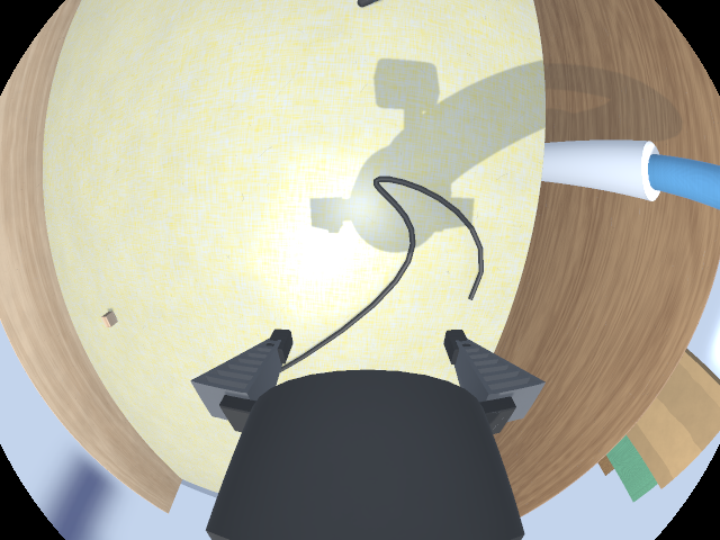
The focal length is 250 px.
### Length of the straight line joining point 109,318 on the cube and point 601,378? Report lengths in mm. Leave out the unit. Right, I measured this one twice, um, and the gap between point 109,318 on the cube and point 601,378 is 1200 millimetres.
1200

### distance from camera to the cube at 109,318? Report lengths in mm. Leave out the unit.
314

